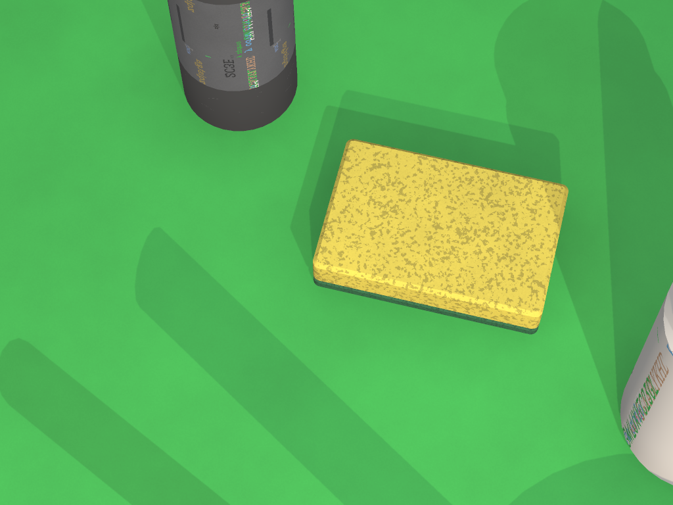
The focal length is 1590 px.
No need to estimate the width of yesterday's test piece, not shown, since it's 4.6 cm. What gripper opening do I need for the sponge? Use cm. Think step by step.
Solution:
Distance ≈ 77.9 cm
Opposite edges: (422, 309), (455, 161)
Apparent size = √((455 - 422)² + (309 - 161)²) = 152 px
True size = distance · apparent size / focal length = 77.9 · 152 / 1590 = 7.4 cm
